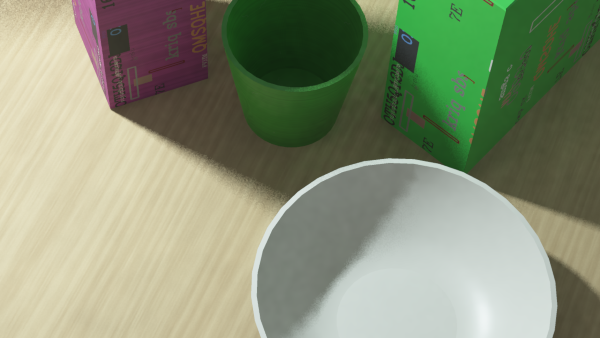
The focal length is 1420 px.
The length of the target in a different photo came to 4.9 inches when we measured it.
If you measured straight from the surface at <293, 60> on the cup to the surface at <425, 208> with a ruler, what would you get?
5.4 inches

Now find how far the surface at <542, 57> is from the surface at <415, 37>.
3.5 inches

